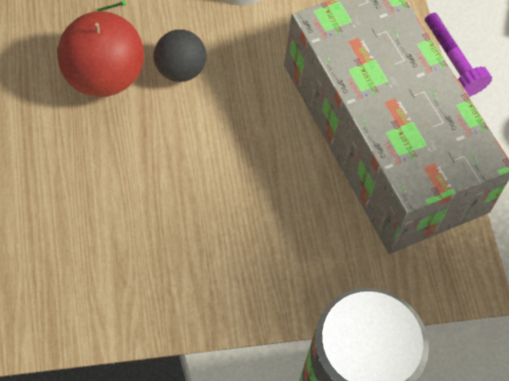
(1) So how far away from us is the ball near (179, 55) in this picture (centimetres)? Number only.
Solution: 82.8
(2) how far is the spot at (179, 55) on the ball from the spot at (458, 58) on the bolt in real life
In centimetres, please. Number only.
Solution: 21.8
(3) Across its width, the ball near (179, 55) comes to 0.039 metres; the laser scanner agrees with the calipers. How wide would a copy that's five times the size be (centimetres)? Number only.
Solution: 19.5
